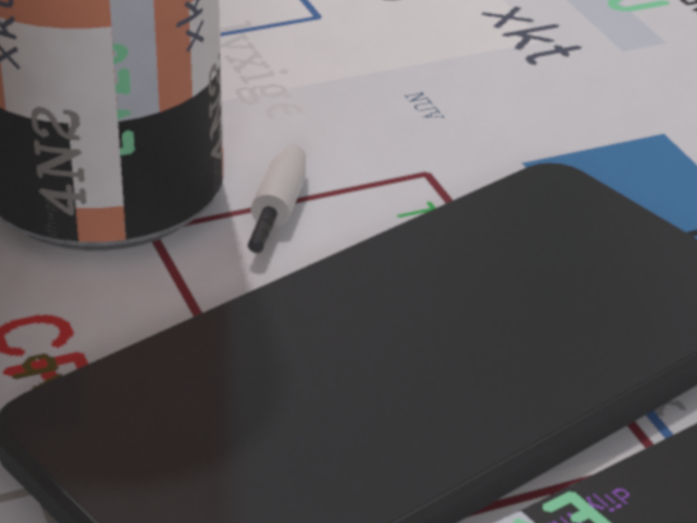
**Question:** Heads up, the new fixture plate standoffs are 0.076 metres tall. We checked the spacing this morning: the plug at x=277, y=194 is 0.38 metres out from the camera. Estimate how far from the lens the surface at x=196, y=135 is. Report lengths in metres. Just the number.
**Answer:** 0.369

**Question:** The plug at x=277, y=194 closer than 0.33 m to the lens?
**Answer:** no

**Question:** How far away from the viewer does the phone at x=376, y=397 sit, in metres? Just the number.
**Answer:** 0.325

